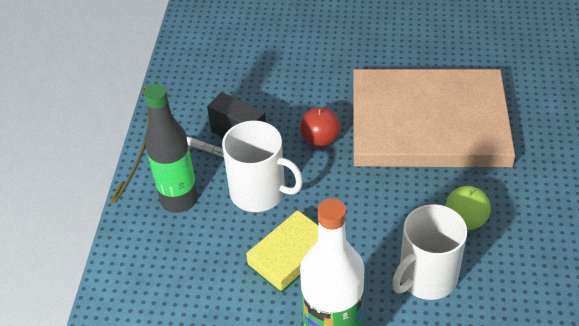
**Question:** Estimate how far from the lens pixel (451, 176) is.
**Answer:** Approximately 133.7 centimeters.

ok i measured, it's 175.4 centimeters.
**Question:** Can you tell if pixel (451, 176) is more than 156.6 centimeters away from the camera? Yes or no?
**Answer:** Yes

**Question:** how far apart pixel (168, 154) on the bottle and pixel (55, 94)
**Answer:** 204.7 centimeters

